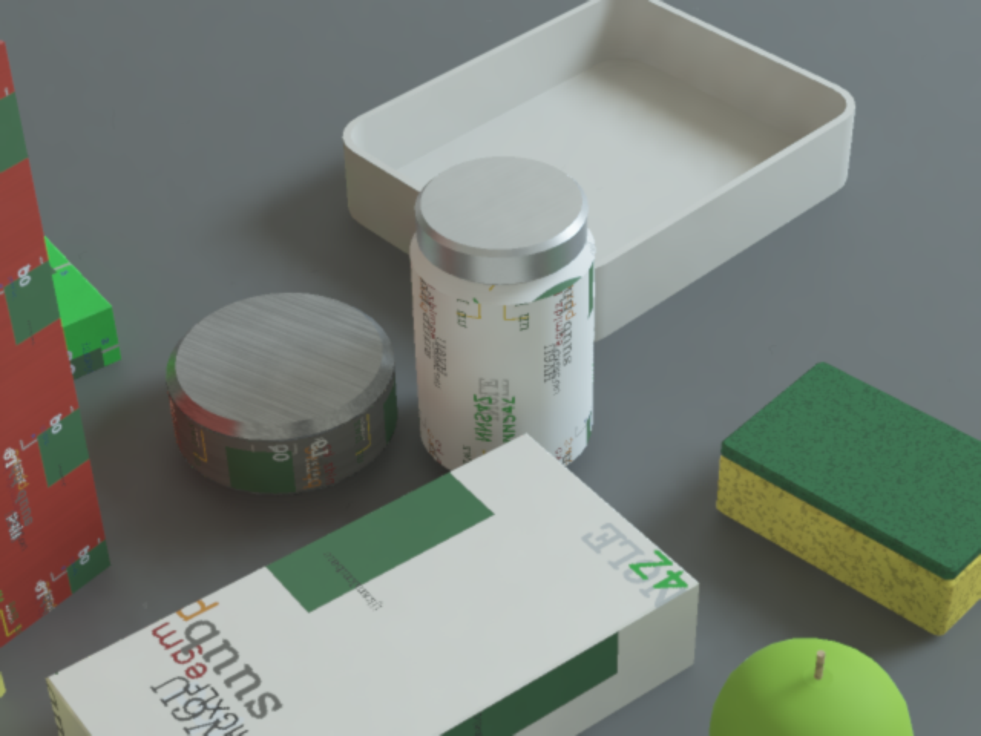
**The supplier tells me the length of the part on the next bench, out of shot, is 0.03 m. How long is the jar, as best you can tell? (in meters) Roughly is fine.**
0.1 m.

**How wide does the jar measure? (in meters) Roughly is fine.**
I'd estimate 0.06 m.

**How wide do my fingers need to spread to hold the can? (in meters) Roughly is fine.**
Probably around 0.08 m.

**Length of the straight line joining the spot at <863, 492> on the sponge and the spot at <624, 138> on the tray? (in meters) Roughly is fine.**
Approximately 0.28 m.

